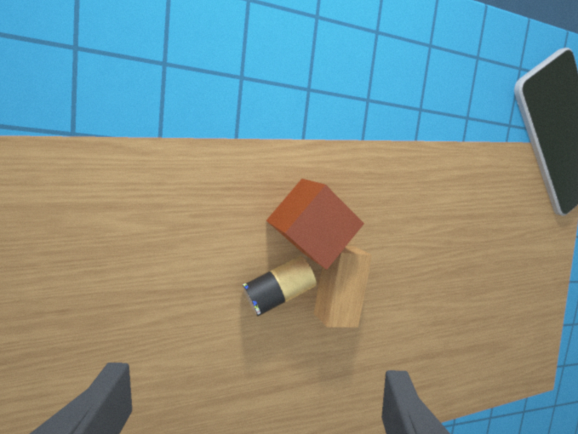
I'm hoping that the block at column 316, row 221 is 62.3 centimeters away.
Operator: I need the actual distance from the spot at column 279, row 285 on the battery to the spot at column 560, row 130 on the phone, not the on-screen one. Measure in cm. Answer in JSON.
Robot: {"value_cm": 31.5}
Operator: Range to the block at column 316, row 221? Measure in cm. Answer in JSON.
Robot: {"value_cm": 27.9}
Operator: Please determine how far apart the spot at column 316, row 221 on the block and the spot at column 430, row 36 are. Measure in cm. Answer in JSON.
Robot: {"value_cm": 18.7}
